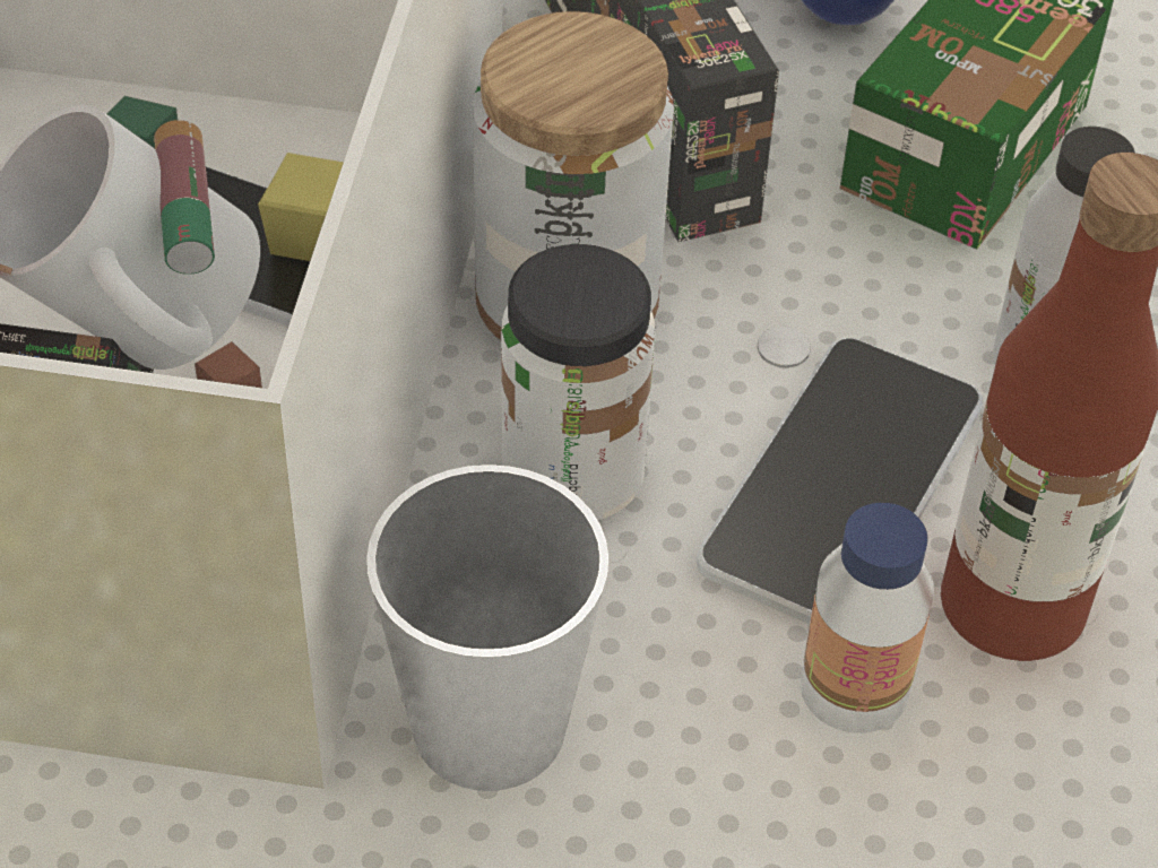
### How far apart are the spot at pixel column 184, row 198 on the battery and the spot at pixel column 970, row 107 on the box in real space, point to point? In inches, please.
14.7 inches

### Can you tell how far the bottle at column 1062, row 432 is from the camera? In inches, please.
31.2 inches

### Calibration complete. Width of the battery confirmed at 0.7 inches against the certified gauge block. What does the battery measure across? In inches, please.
0.7 inches

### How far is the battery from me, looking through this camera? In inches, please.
34.2 inches

